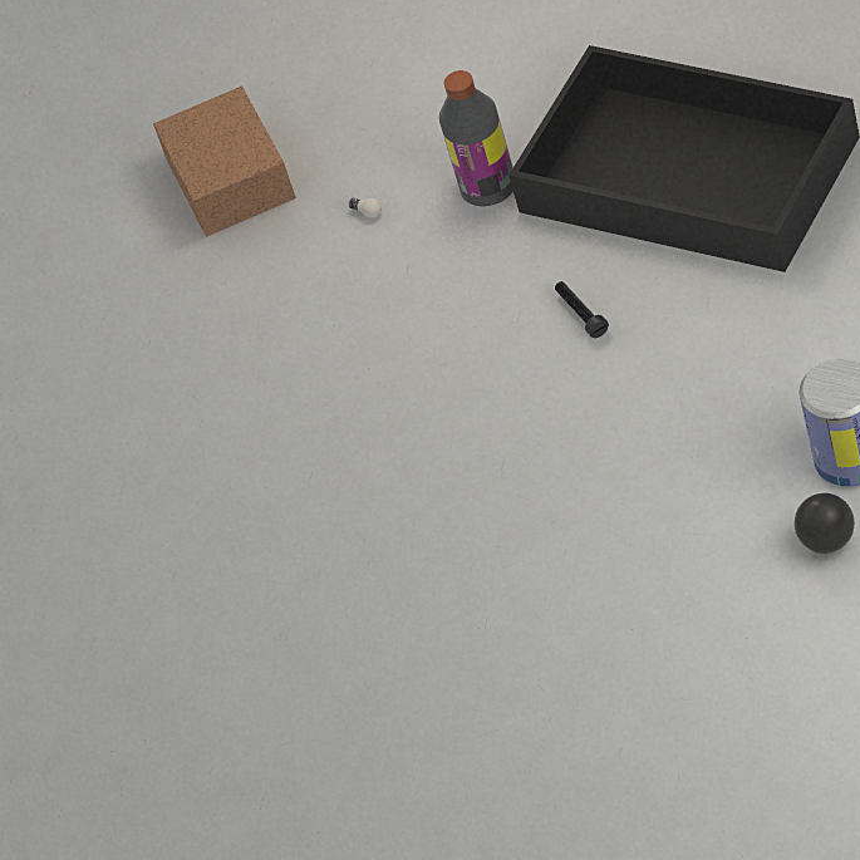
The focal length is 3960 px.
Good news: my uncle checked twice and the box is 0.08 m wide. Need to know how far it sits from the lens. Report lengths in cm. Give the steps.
Actual size ~ 8.0 cm (from the question)
Edge pixels: (177, 181), (270, 141)
Apparent size = sqrt((270 - 177)**2 + (181 - 141)**2) = 101 px
Depth = focal length * actual size / apparent size = 3960 * 8.0 / 101 = 313.7 cm
